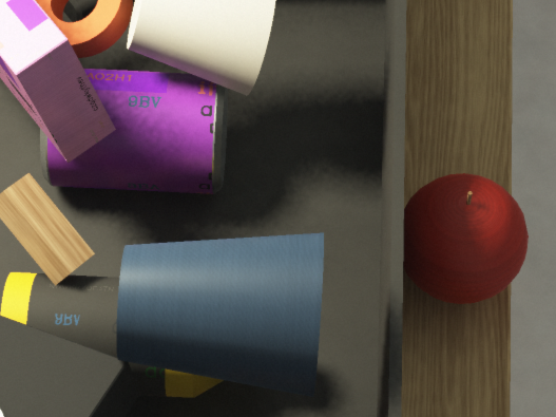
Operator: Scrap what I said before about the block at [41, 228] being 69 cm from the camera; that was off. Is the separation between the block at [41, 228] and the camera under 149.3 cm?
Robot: Yep.
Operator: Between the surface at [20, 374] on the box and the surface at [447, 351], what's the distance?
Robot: Approximately 27.1 cm.
